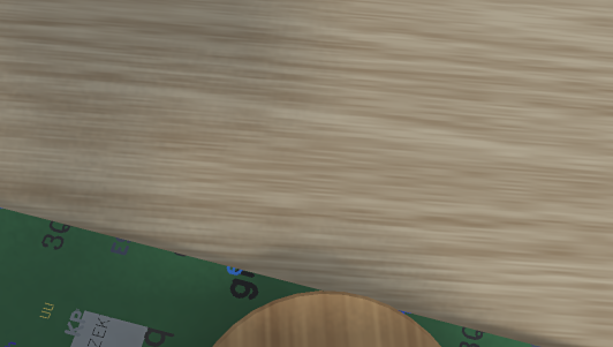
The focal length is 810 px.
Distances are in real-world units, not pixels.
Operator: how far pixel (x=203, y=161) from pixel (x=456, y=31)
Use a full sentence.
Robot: Pixel (x=203, y=161) and pixel (x=456, y=31) are 81 mm apart.
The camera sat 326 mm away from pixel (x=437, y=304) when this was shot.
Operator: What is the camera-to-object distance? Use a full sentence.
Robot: Along the camera's viewing axis, pixel (x=437, y=304) is 326 mm out.
